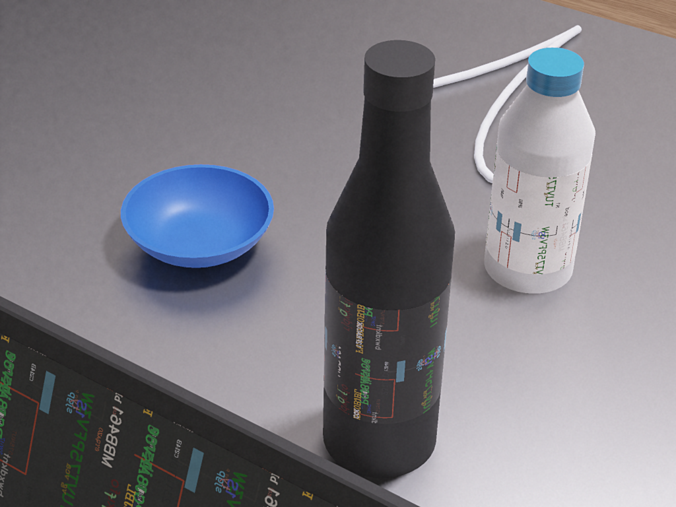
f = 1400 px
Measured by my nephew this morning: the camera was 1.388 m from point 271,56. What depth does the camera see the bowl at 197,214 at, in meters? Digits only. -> 1.179
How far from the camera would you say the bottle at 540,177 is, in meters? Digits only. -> 1.044
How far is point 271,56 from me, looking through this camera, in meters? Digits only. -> 1.388
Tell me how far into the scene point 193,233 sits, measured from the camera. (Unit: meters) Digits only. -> 1.16
